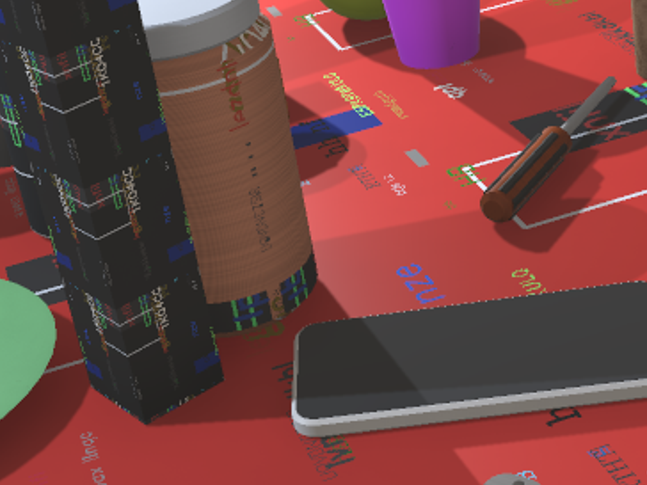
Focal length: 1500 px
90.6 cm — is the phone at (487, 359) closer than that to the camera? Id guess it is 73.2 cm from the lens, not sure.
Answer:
yes
